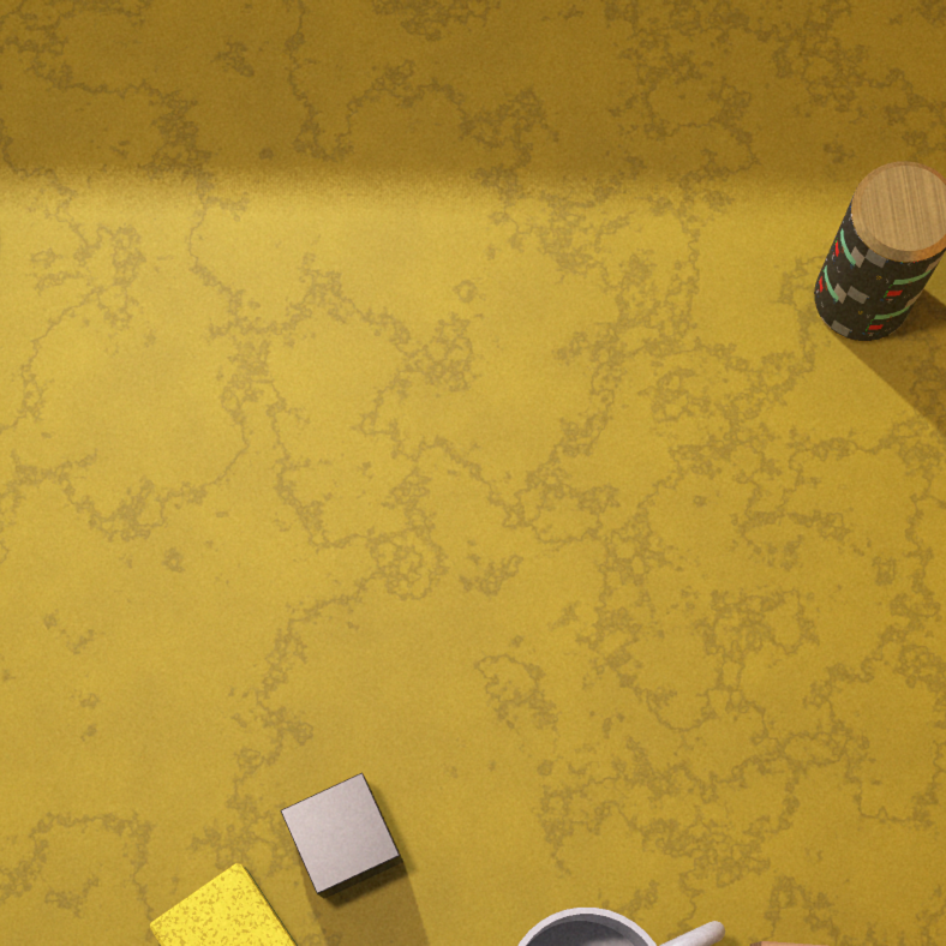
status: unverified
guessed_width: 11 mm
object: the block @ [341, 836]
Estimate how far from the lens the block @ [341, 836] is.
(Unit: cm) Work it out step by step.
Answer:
True size ≈ 4.6 cm
Opposite edges: (300, 855), (383, 817)
Size in the image = sqrt((383 - 300)^2 + (855 - 817)^2) = 91 px
Focal length ≈ 2070 px
Depth = focal length * true size / size in the image = 2070 * 4.6 / 91 = 104.6 cm
